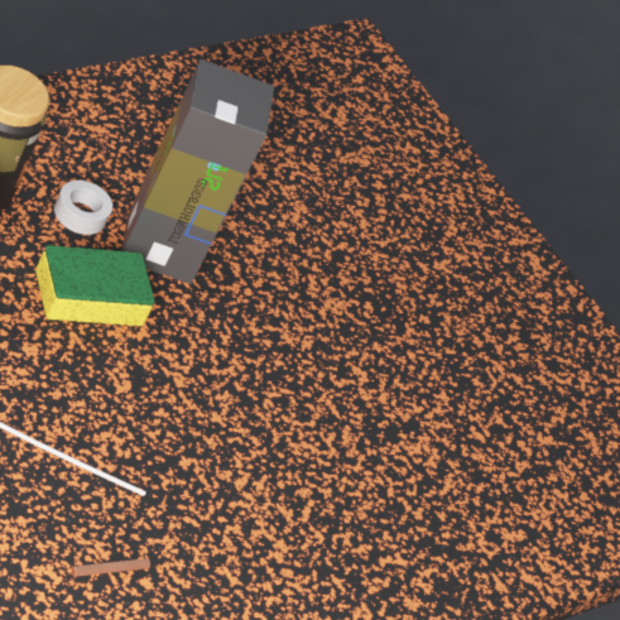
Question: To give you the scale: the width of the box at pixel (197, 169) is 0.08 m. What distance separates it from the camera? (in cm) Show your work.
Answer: Actual span = 8.0 cm, as given
Edges: (156, 152), (237, 190)
Apparent span = √((237 - 156)² + (190 - 152)²) = 89 px
Focal length ≈ 2610 px
Depth = focal length · actual span / apparent span = 2610 · 8.0 / 89 = 234.6 cm
